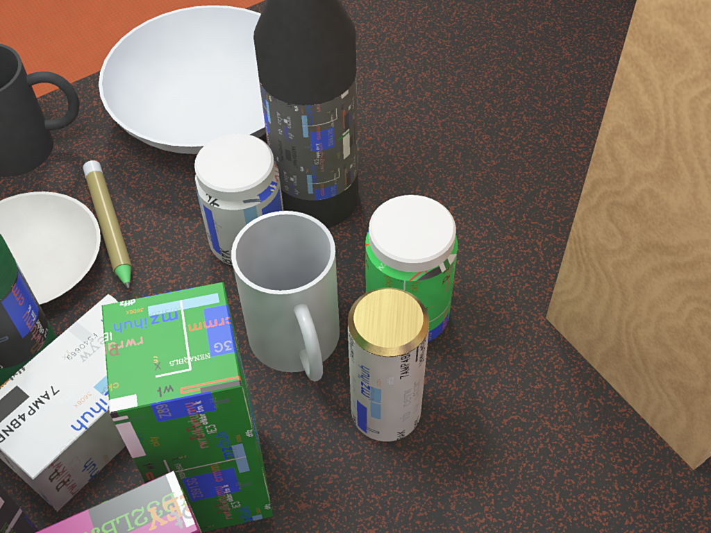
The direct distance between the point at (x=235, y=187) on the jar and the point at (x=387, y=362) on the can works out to 20.2 cm.
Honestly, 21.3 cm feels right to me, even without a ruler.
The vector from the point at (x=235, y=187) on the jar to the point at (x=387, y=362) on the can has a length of 20.2 cm.
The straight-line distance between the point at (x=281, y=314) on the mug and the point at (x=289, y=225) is 7.2 cm.
